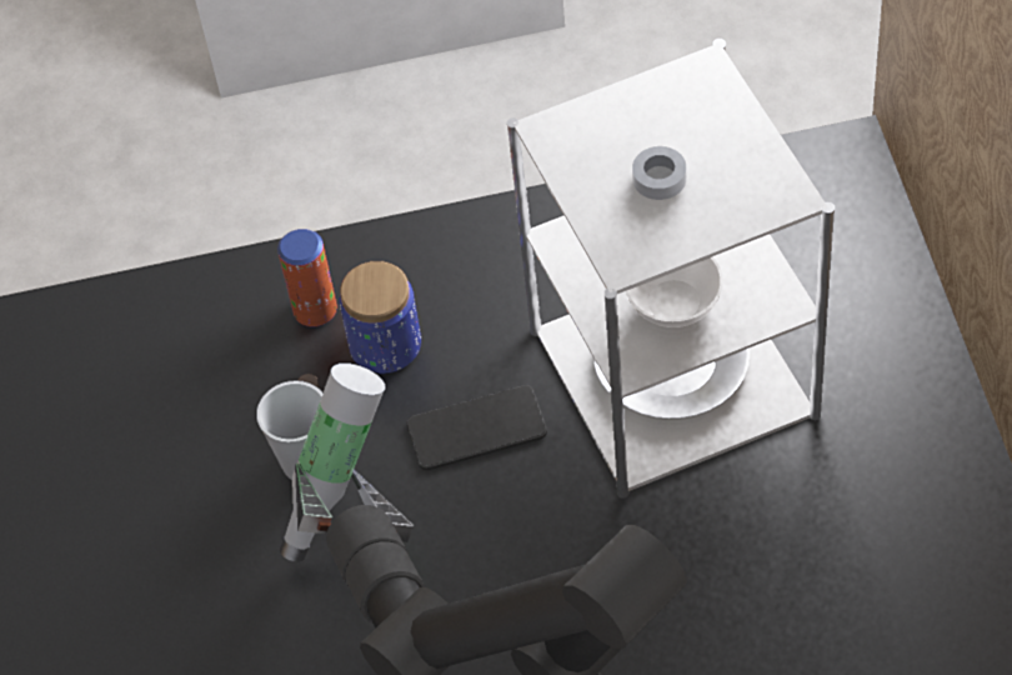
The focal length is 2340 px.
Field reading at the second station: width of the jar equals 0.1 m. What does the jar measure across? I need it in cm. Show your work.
Real span ≈ 10.0 cm (given)
No estimate is needed, so the answer is 10.0 cm.
